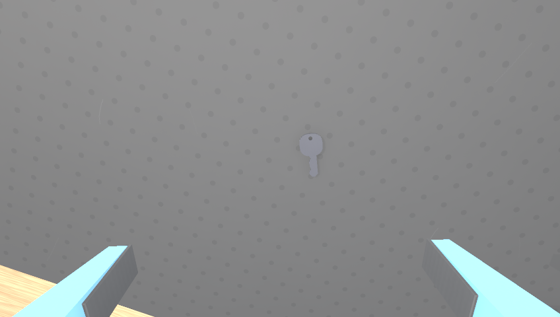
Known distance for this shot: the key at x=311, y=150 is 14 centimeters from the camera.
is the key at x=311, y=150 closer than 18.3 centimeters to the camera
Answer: yep
